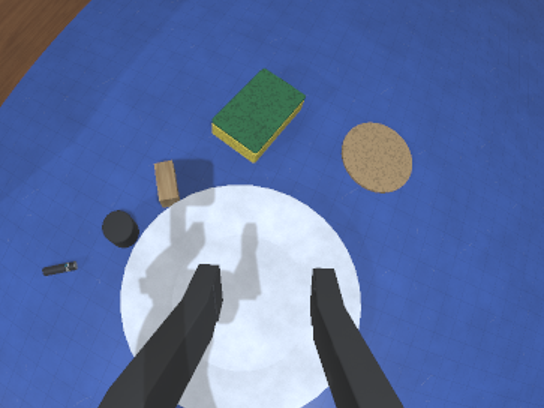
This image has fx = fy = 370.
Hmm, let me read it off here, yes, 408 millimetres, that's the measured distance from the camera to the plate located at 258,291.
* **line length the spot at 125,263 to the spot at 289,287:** 191 millimetres
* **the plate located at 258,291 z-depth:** 408 millimetres
